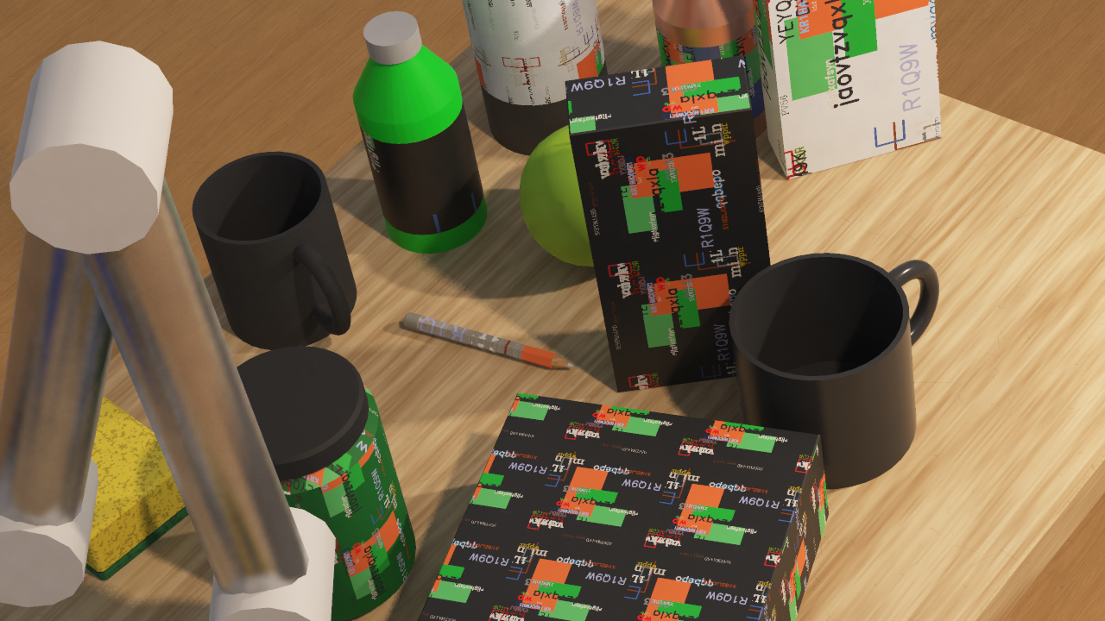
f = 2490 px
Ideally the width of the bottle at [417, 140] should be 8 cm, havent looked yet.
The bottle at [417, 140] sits 138 cm from the camera.
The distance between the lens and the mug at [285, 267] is 136 cm.
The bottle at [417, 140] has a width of 6 cm.
